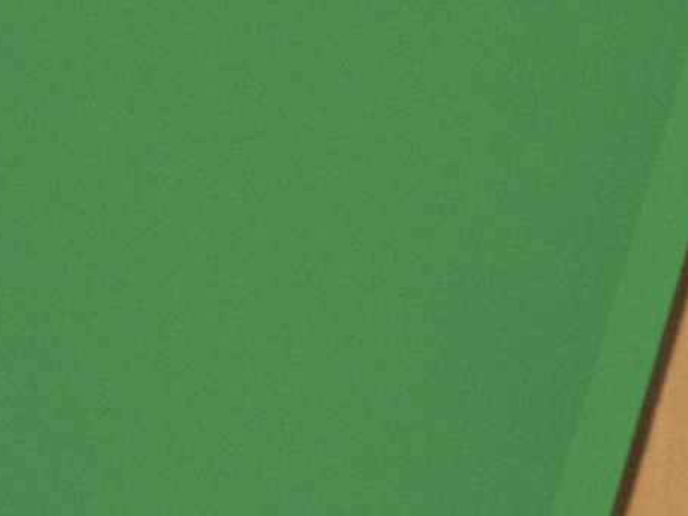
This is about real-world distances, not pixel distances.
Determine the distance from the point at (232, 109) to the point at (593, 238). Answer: 4.1 cm
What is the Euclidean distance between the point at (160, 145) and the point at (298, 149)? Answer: 1.5 cm
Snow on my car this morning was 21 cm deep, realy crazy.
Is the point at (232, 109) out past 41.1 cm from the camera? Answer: no
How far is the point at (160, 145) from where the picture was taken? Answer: 30.5 cm
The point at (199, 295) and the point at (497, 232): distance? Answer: 3.2 cm
